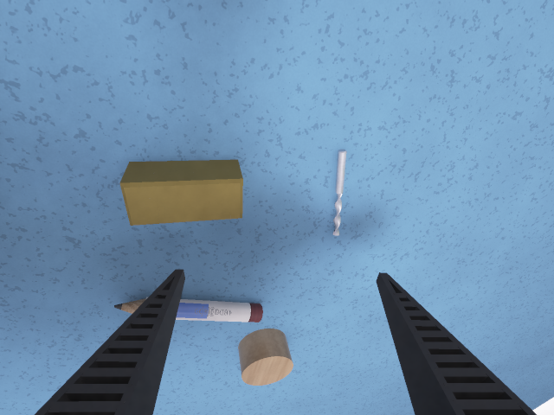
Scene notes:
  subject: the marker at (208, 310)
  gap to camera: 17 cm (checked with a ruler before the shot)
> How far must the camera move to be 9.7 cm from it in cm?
7.3
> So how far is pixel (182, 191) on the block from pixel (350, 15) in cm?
9.2
